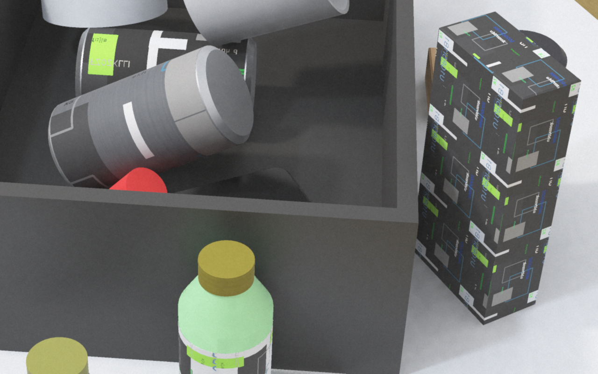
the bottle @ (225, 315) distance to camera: 73 centimeters
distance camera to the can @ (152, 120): 87 centimeters
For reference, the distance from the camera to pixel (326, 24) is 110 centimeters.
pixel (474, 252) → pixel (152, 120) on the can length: 21 centimeters
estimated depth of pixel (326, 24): 110 centimeters
